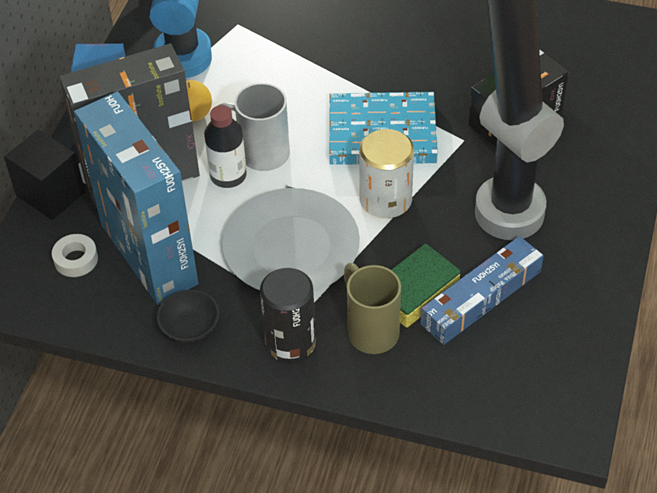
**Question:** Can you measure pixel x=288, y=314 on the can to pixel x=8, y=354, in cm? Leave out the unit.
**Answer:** 92

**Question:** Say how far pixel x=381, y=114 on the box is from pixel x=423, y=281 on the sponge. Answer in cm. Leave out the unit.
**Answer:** 32

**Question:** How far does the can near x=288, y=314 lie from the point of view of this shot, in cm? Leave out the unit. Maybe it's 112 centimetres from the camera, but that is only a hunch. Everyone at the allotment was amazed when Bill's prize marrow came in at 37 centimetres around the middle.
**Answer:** 164

